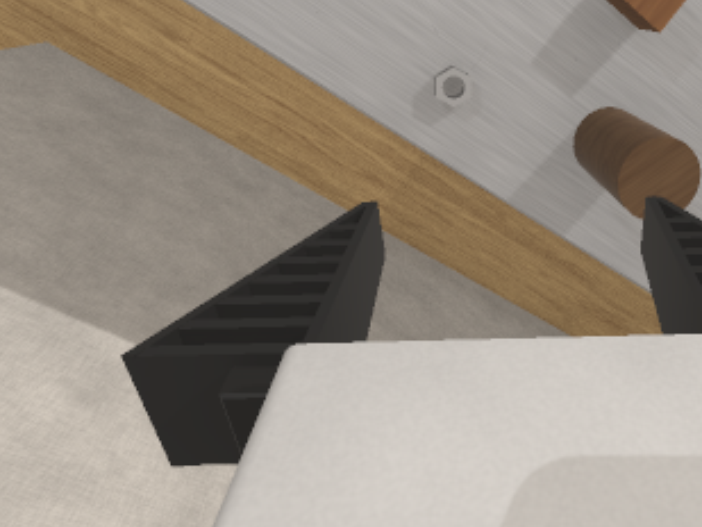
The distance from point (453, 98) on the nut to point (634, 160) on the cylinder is 10.9 centimeters.
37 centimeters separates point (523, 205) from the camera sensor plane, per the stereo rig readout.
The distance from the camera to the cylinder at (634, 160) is 27.3 centimeters.
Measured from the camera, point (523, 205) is 37 centimeters away.
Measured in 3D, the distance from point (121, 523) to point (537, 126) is 37.3 centimeters.
